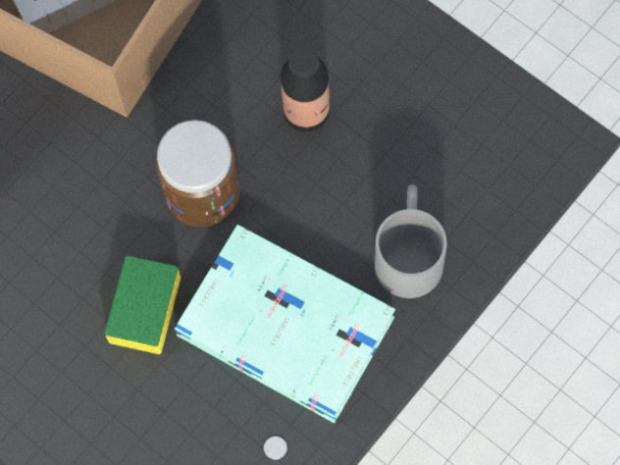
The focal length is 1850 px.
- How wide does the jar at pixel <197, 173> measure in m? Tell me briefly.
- Probably around 0.08 m.
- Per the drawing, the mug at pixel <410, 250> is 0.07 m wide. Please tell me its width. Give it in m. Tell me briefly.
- From what you told me, 0.07 m.
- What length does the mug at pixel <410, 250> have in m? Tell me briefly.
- 0.11 m.
